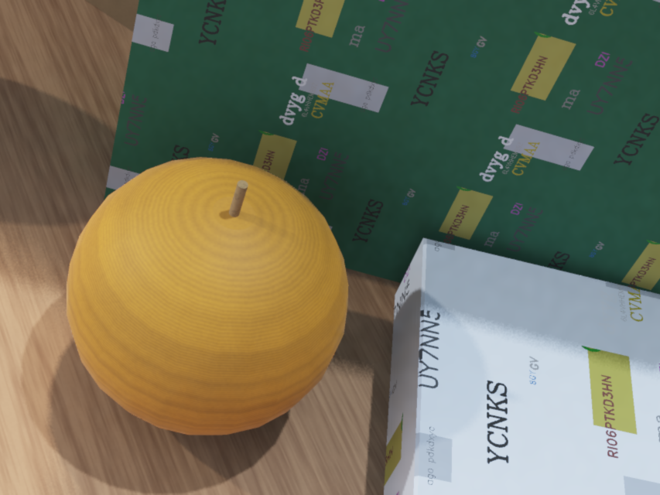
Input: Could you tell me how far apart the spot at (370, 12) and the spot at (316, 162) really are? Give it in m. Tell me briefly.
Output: Estimated: 0.054 meters.
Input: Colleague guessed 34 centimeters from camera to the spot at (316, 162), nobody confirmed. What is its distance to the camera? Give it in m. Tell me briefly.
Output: Maybe 0.332 meters.
